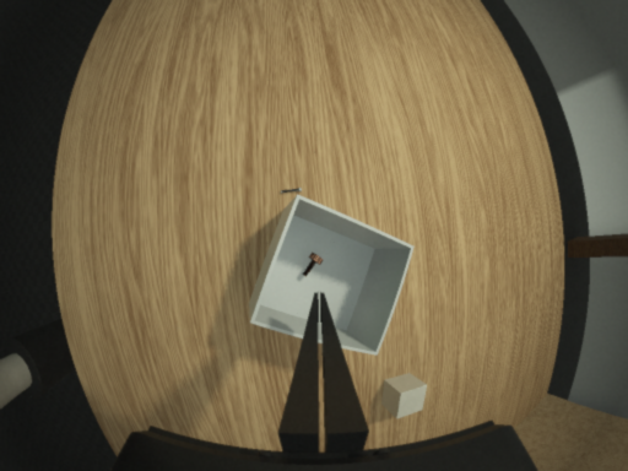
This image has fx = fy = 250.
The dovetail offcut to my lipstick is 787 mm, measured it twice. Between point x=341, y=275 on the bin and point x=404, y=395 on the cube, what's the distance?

approximately 167 mm

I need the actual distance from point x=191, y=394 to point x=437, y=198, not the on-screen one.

approximately 394 mm

